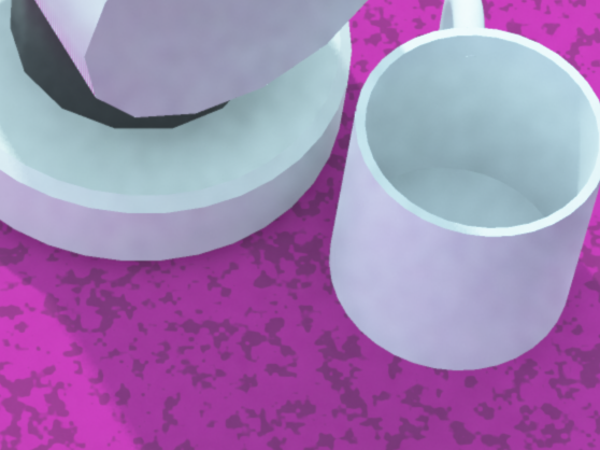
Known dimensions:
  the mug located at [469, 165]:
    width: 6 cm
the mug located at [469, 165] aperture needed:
6 cm.
